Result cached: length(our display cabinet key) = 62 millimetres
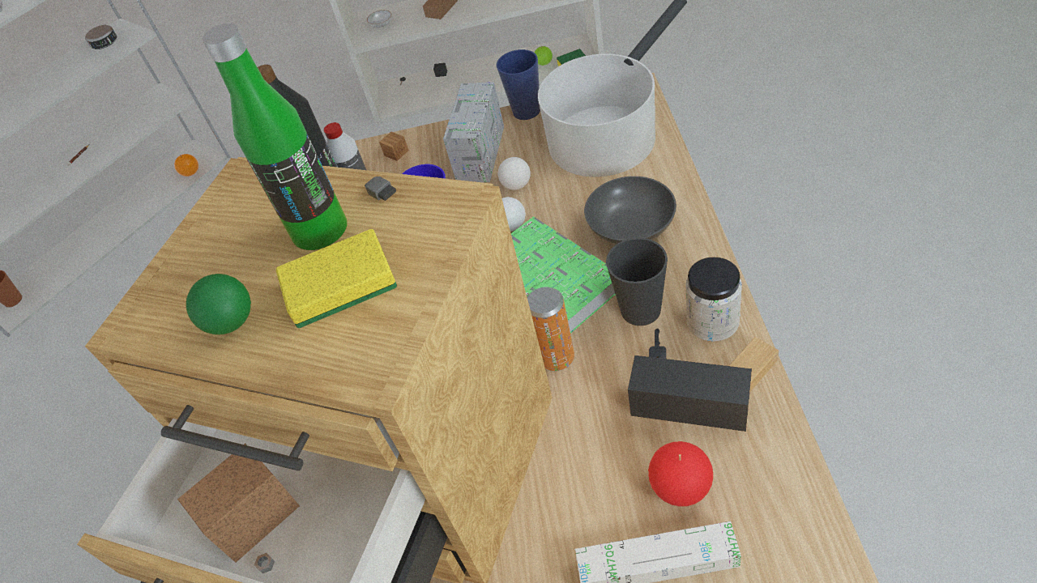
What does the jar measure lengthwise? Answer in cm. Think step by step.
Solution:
Depth ≈ 111.8 cm
Endpoints: (714, 257), (714, 340)
Apparent size = 340 - 257 = 83 px
Focal length ≈ 810 px
Physical size = depth × apparent size / focal length = 111.8 × 83 / 810 = 11.5 cm
